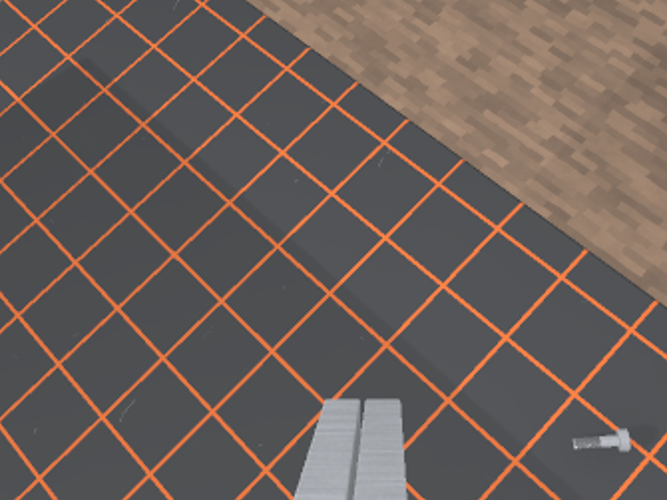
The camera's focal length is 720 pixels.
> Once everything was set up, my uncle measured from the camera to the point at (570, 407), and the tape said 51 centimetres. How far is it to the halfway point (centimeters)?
That would be 25.5 centimetres.
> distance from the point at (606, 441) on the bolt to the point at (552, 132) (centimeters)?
Straight line: 153.4 centimetres.
